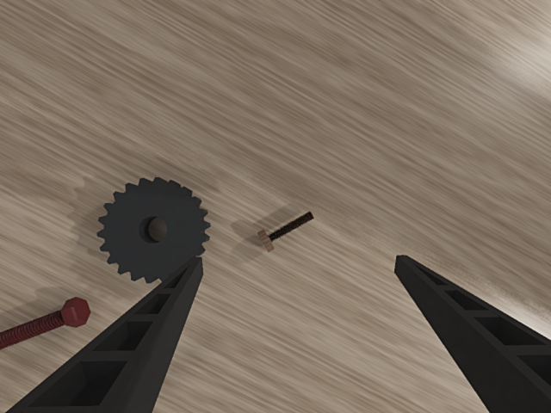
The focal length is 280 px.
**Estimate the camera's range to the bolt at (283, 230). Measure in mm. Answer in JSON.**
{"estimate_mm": 149}

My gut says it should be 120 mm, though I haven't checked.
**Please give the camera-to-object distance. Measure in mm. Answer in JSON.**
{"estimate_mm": 149}

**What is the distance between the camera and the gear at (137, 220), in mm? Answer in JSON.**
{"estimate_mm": 138}

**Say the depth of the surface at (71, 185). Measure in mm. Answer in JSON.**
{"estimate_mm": 149}

